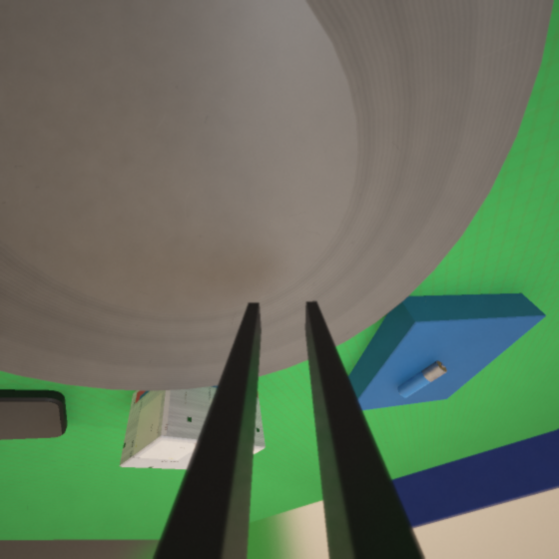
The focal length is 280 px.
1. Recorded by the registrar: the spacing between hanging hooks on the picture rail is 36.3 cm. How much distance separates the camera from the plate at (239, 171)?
Approximately 11.8 cm
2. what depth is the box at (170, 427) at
Approximately 17.7 cm
